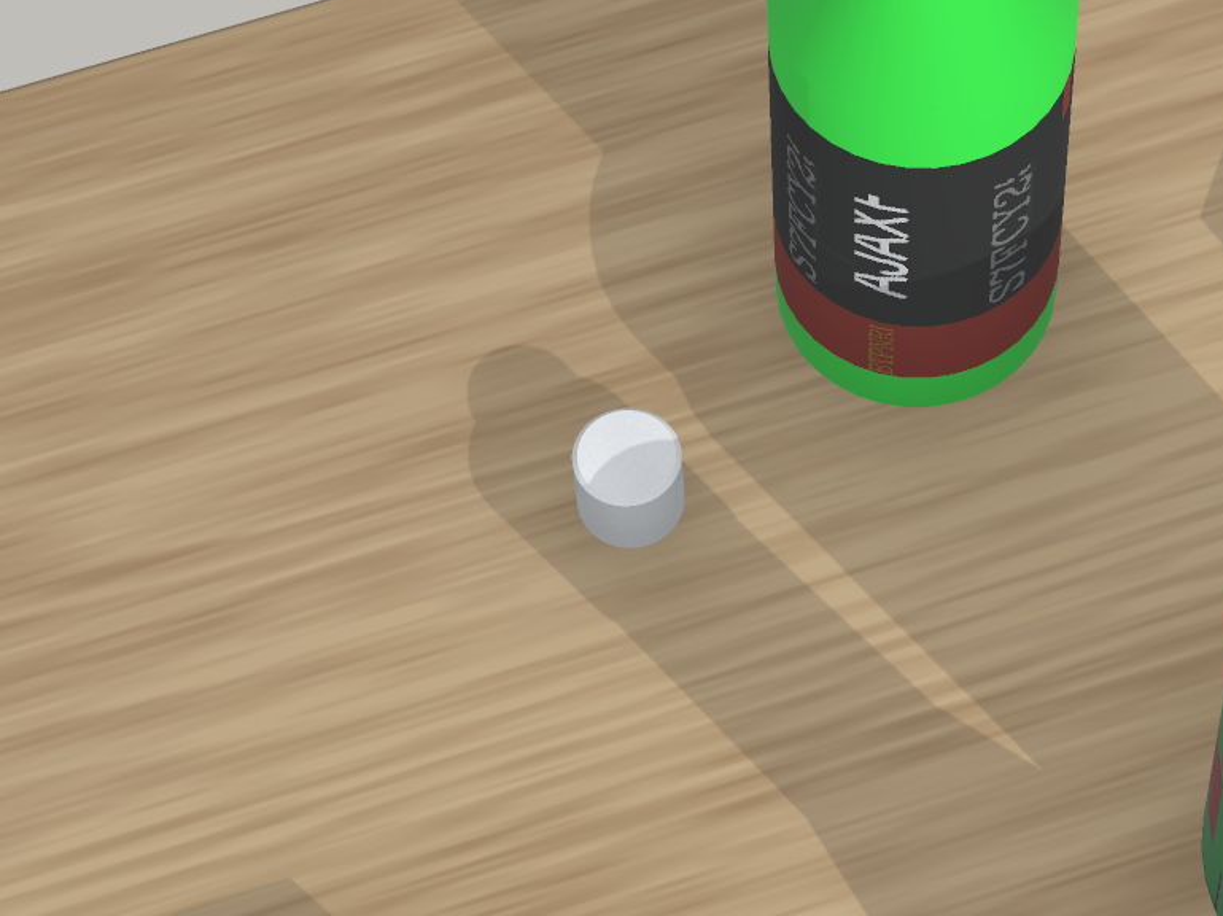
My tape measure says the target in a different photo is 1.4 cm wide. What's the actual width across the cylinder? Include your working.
Distance from the camera ≈ 108.9 cm
Edges: (575, 482), (683, 474)
Size in the image = √((683 - 575)² + (482 - 474)²) = 108 px
Focal length ≈ 4810 px
Real size = distance from the camera × size in the image / focal length = 108.9 × 108 / 4810 = 2.4 cm
